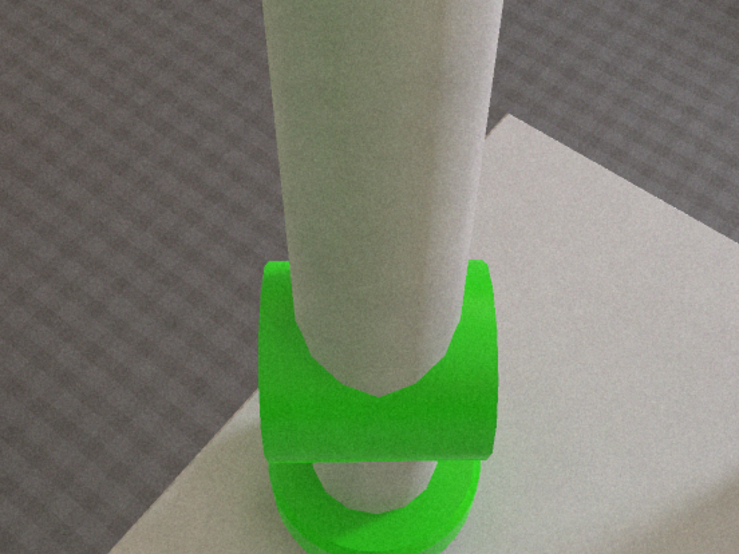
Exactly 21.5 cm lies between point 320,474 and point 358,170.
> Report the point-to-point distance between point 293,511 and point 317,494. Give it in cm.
Approximately 1.3 cm
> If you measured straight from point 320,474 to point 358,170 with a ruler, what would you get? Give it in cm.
21.5 cm
